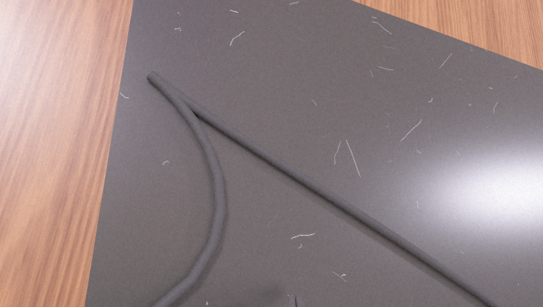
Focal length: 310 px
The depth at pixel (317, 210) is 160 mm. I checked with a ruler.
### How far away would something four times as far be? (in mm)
640 mm

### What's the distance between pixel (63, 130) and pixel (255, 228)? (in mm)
90 mm

